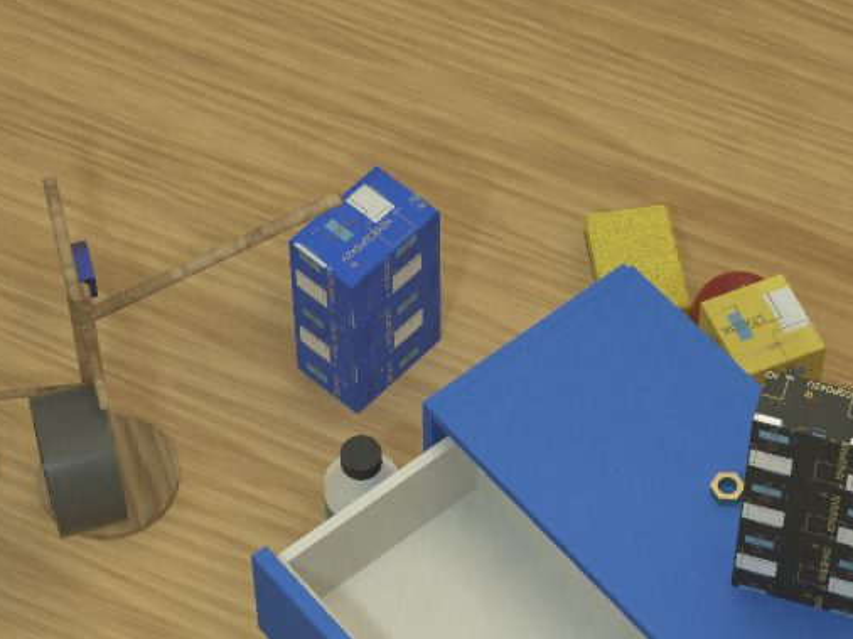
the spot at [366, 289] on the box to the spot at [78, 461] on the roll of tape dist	28 centimeters
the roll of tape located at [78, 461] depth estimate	217 centimeters
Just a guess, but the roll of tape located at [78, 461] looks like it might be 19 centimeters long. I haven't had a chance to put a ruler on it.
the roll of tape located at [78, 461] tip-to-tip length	10 centimeters
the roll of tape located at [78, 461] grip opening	5 centimeters
